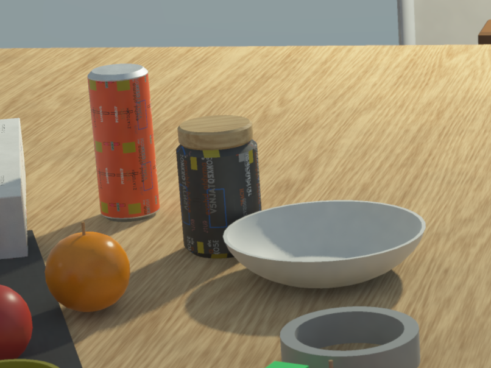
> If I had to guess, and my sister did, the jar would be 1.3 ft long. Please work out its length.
Around 0.4 ft
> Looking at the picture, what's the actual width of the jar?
Around 0.2 ft
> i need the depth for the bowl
Around 4.8 ft
